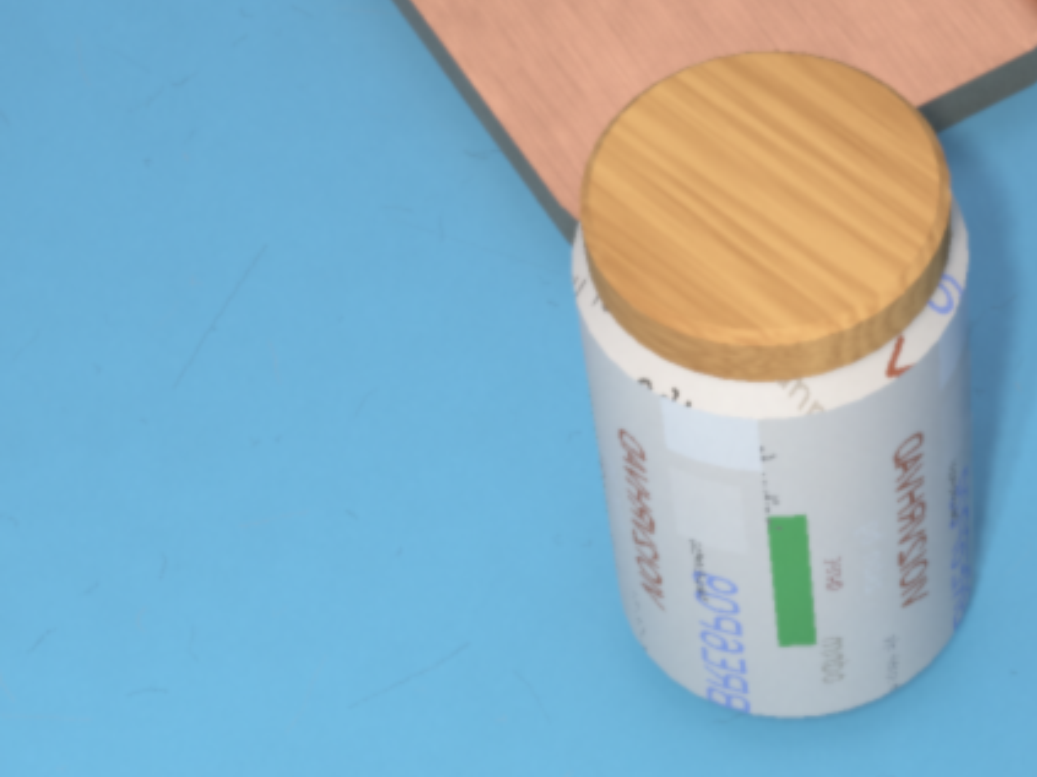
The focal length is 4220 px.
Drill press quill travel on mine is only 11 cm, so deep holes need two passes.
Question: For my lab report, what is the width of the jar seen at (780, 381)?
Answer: 6.9 cm.

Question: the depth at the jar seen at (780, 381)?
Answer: 73.6 cm.

